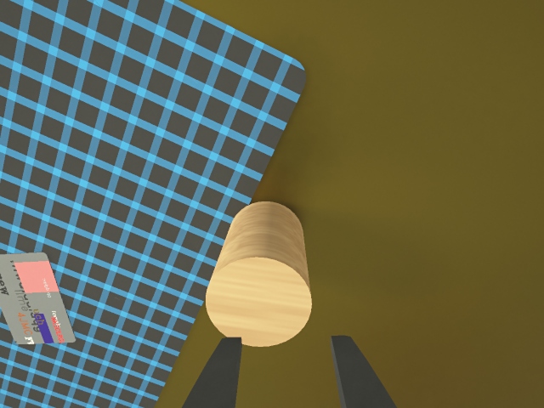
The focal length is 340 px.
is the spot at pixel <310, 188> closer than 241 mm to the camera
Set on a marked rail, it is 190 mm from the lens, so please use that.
Yep

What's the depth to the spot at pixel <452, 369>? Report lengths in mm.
231 mm

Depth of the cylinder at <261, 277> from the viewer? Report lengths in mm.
134 mm

